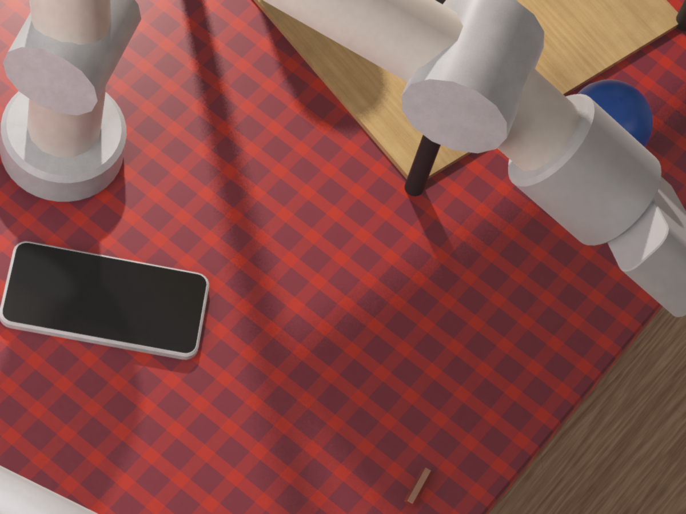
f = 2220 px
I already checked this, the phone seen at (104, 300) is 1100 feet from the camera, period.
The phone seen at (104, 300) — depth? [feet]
That 1100 feet doesn't fit this picture. I'd estimate 5.2 feet.
